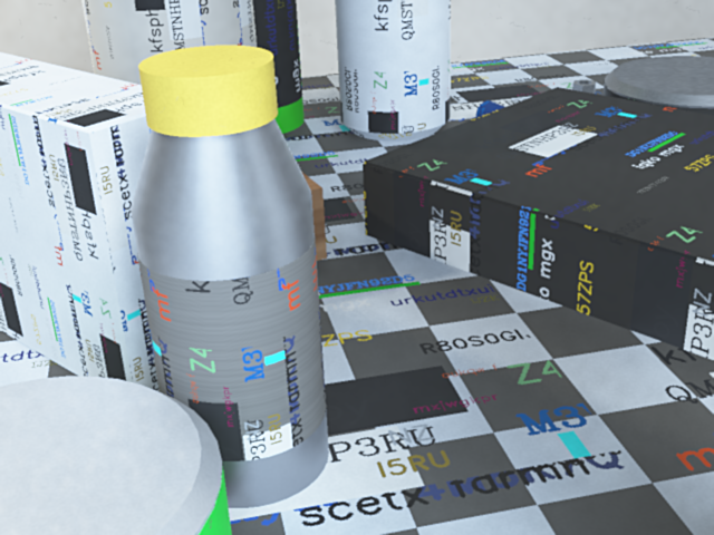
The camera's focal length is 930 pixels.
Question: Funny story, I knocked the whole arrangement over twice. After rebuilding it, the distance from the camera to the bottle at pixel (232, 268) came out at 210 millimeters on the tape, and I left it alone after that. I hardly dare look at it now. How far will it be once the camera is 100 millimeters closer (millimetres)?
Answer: 110 millimeters

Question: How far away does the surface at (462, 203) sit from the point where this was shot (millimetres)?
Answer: about 347 millimeters

